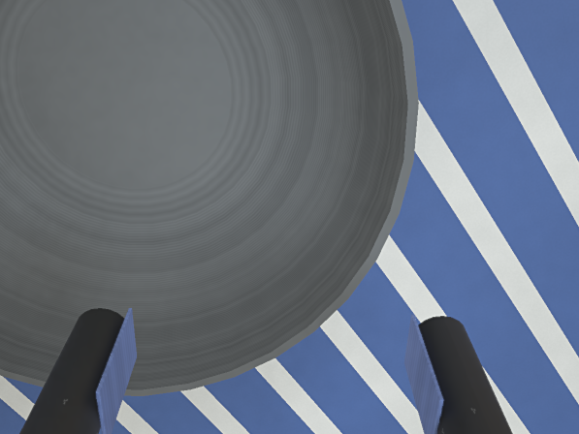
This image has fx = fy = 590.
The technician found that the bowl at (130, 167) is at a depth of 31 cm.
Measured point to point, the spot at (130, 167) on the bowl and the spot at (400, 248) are 15.5 cm apart.
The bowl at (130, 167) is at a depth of 31 cm.
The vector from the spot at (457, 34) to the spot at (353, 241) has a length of 11.3 cm.
